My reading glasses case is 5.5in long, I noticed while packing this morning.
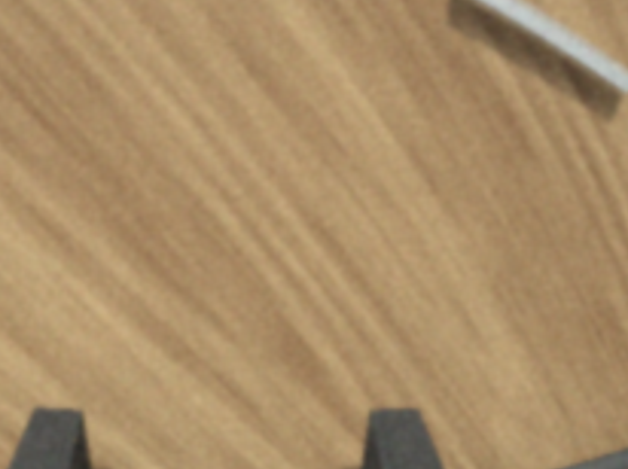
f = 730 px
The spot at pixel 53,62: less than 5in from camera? Yep
